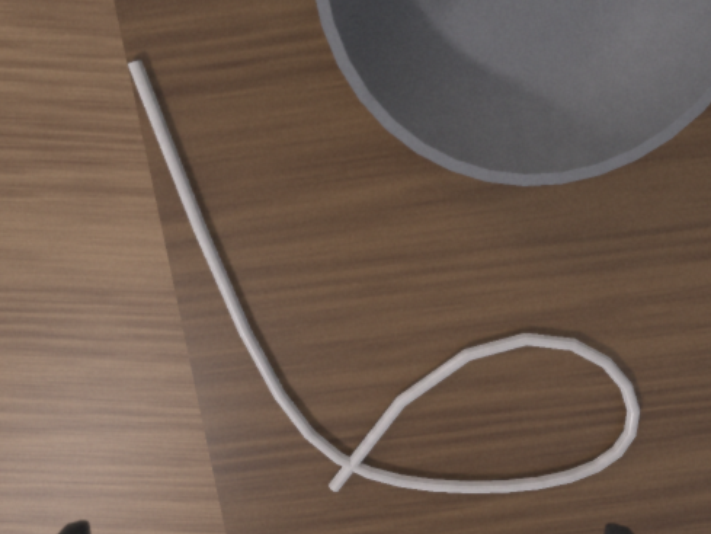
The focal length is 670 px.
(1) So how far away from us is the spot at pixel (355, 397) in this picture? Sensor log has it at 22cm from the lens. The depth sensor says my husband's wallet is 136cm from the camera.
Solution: The scene depth at the spot at pixel (355, 397) is 22cm.
